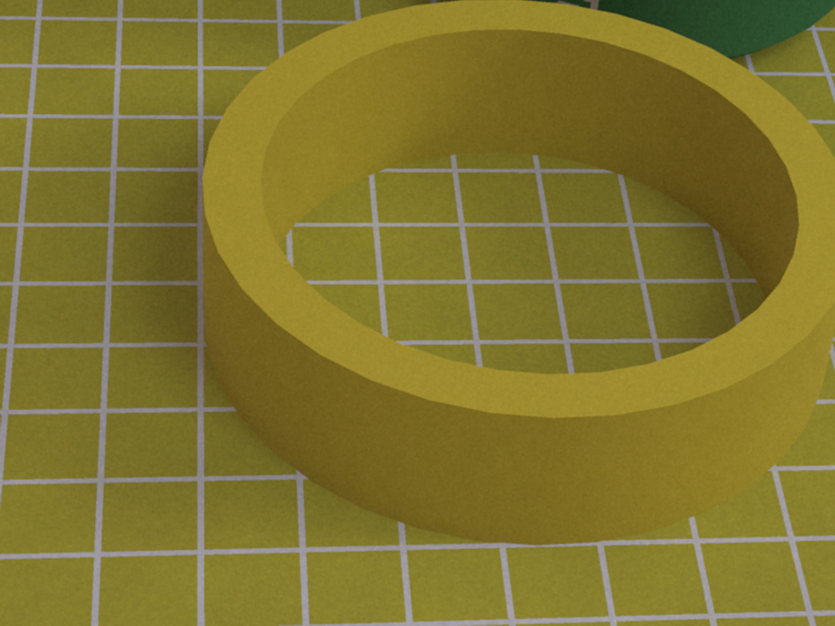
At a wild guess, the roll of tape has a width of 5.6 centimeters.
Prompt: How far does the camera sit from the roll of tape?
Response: 30.1 centimeters.

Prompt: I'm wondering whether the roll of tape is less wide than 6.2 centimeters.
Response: No.

